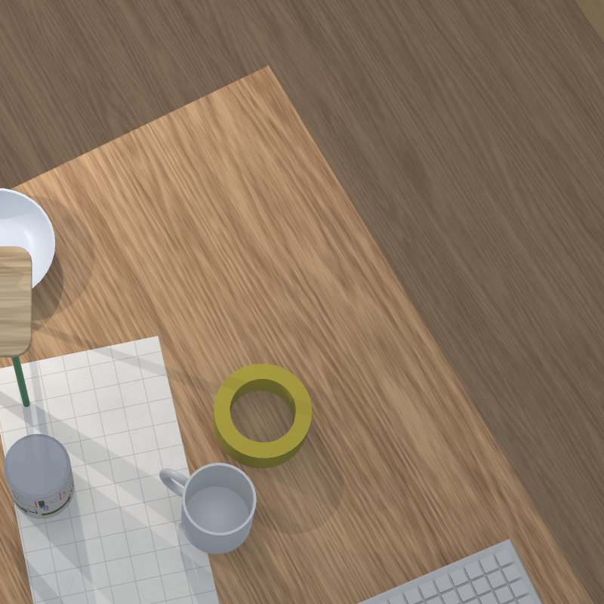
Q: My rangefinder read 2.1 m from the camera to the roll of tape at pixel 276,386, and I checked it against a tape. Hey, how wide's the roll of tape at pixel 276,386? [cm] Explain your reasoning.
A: Distance from the camera ≈ 210.0 cm, as given
Edges: (213, 416), (311, 416)
Size in pixels = 311 - 213 = 98 px
Focal length ≈ 1850 px
Physical size = distance from the camera * size in pixels / focal length = 210.0 * 98 / 1850 = 11.1 cm
